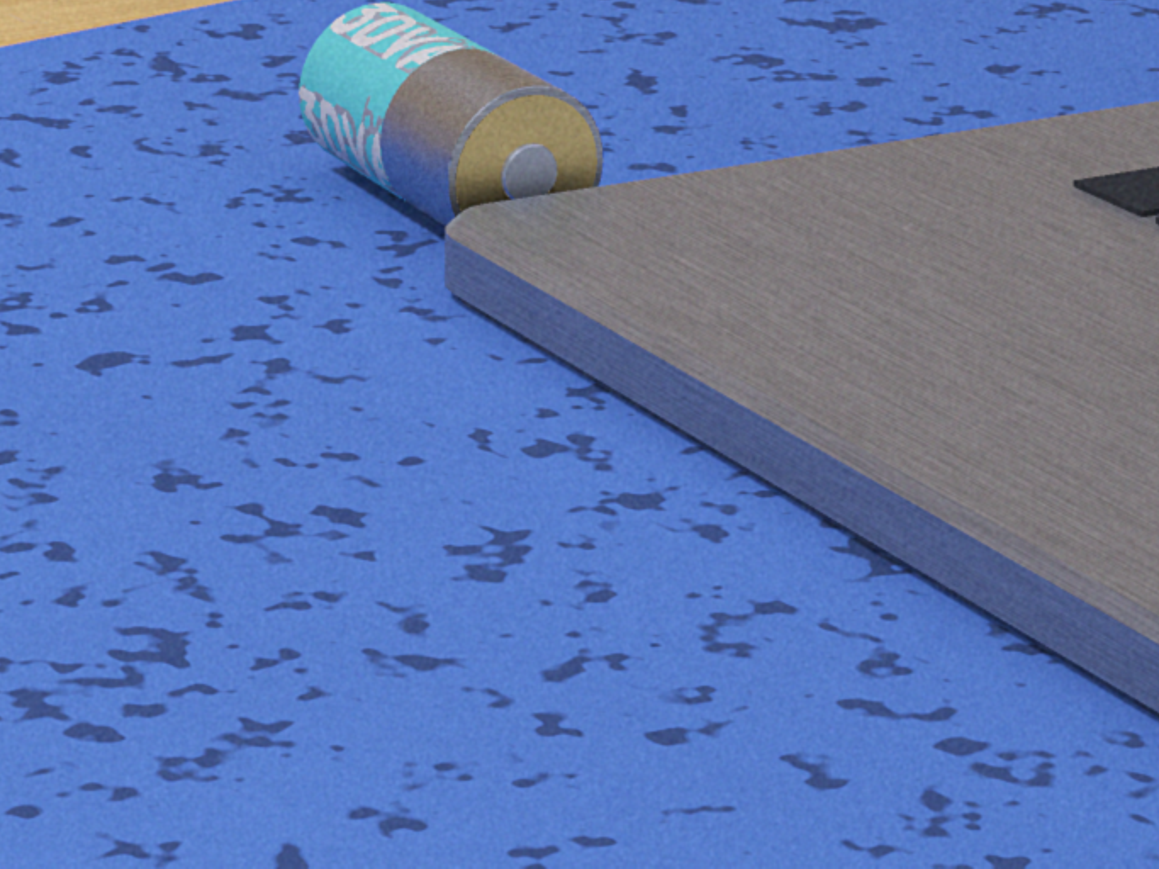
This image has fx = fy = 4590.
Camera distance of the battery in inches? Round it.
About 26 inches from the camera.

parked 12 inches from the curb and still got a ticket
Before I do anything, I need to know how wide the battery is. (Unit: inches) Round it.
1 inch, roughly.

